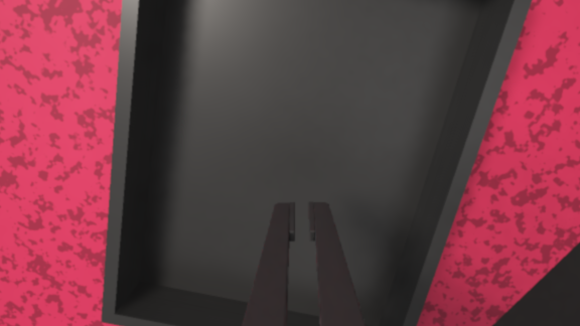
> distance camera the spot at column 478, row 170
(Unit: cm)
In camera coordinates, the spot at column 478, row 170 has a depth of 20.9 centimeters.
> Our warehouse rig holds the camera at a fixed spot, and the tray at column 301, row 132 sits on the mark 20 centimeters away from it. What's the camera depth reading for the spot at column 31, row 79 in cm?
The distance between the lens and the spot at column 31, row 79 is 20.2 centimeters.
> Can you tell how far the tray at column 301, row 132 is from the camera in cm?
Along the camera's viewing axis, the tray at column 301, row 132 is 20 centimeters out.
